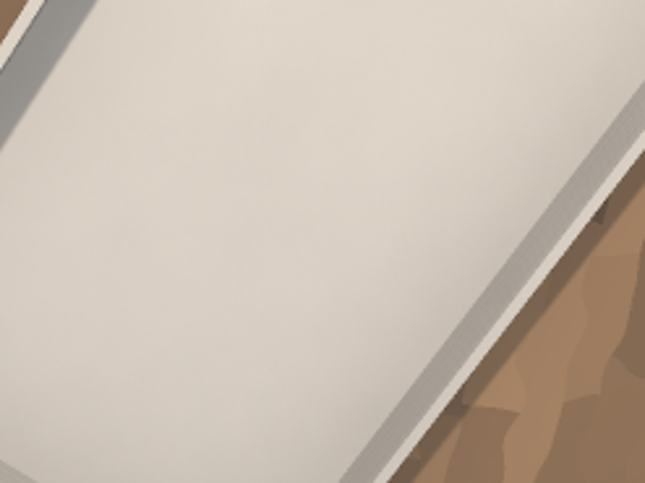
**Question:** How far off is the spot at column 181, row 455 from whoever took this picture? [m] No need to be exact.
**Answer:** 0.38 m

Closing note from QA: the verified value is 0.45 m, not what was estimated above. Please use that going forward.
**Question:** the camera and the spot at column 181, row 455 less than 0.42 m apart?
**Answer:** no

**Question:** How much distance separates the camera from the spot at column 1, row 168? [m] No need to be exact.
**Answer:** 0.42 m

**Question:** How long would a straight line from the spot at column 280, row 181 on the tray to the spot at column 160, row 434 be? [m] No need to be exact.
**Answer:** 0.1 m

